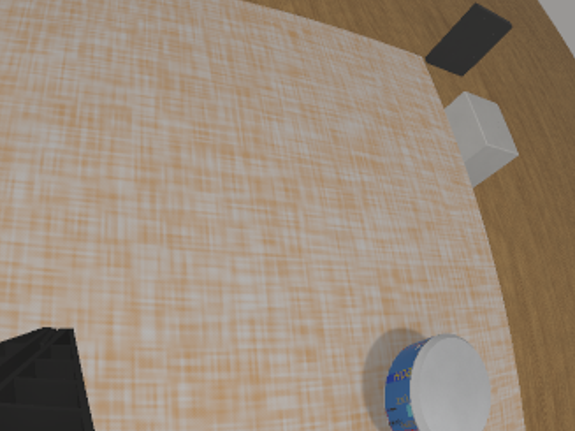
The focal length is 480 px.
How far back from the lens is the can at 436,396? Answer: Its depth is about 12 inches.
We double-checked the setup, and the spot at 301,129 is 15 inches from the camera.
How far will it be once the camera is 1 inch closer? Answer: Going by the figure you gave, it's 14 inches.
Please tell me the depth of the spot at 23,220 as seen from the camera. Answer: Depth: 10 inches.
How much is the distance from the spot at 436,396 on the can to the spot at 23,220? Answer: I get 11 inches.
